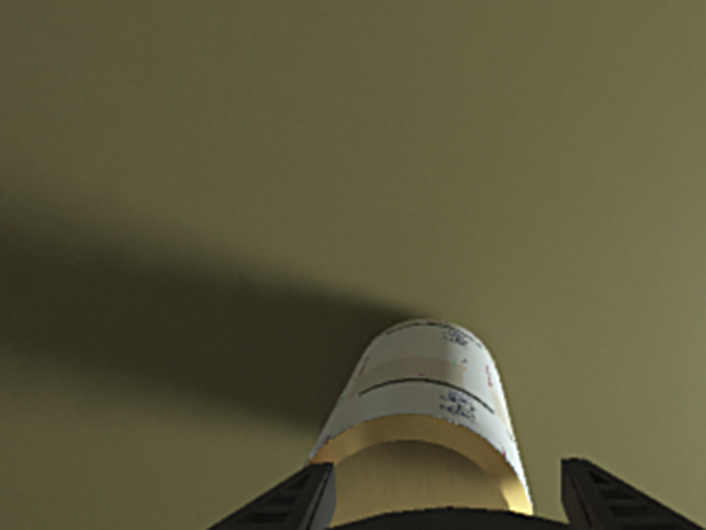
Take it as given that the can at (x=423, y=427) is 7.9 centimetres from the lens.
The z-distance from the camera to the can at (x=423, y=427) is 7.9 centimetres.
